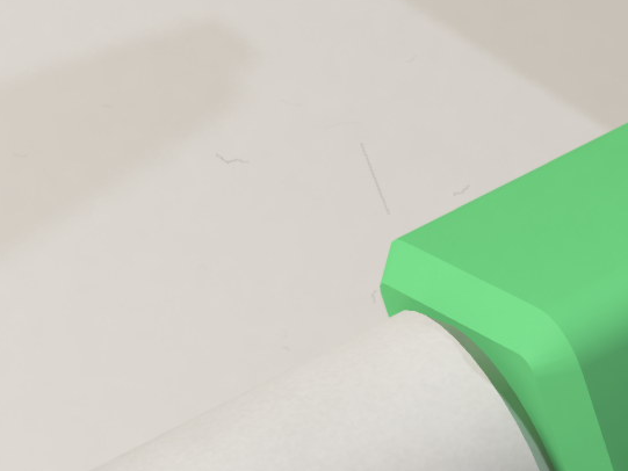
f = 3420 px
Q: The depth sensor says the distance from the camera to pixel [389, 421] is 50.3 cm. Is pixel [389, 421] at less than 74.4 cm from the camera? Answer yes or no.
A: Yes.
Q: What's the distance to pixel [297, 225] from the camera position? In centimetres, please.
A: 86.3 cm.
